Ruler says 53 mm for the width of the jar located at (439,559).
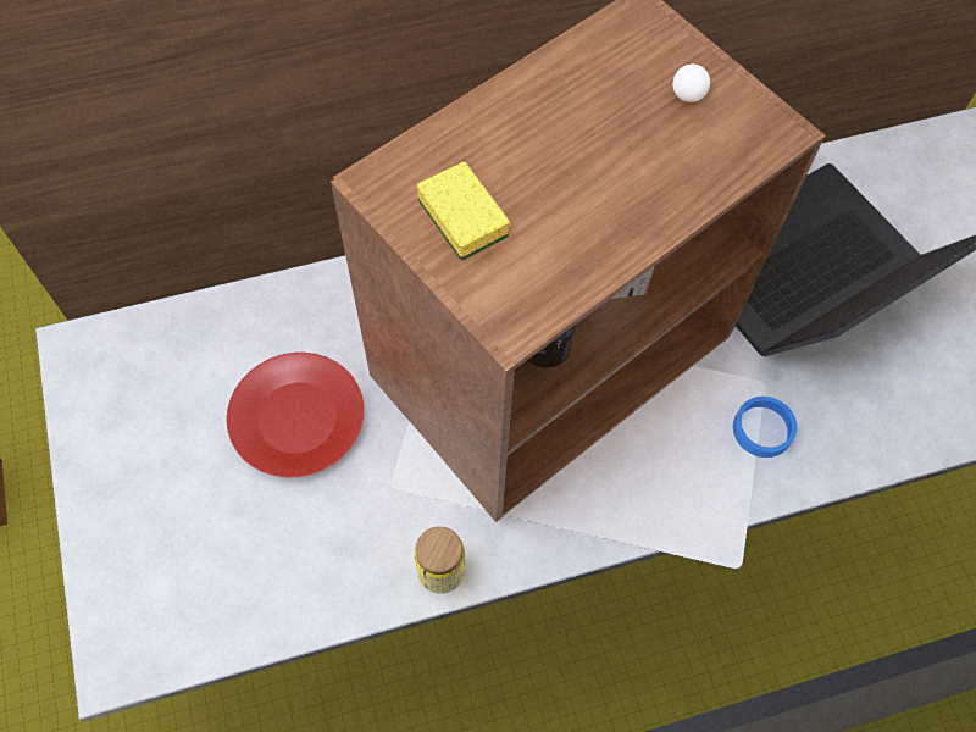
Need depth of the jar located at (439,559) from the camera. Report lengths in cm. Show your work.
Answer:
True size = 5.3 cm (your figure)
Endpoints: (415, 559), (464, 559)
Apparent size = 464 − 415 = 49 px
Focal length ≈ 1030 px
Distance from the camera = focal length × true size ÷ apparent size = 1030 × 5.3 ÷ 49 = 111.4 cm
